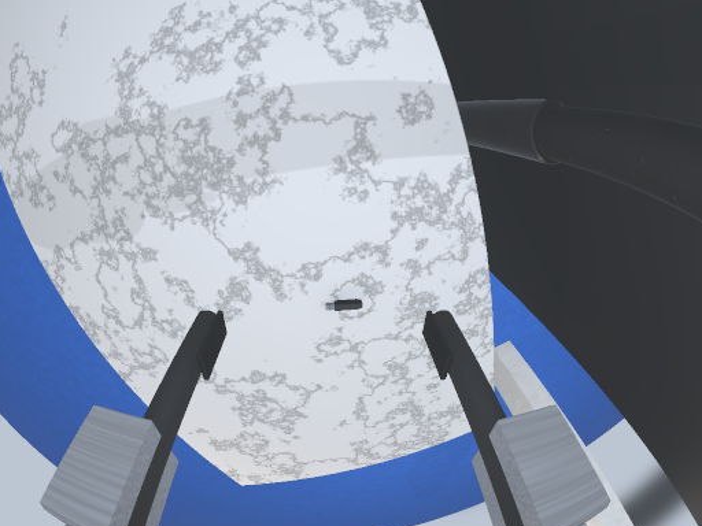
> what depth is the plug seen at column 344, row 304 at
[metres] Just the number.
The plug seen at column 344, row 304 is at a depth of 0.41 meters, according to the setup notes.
0.41
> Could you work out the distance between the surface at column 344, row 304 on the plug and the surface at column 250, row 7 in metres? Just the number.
0.386
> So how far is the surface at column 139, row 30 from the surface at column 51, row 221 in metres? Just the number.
0.308
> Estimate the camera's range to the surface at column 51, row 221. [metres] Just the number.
0.307
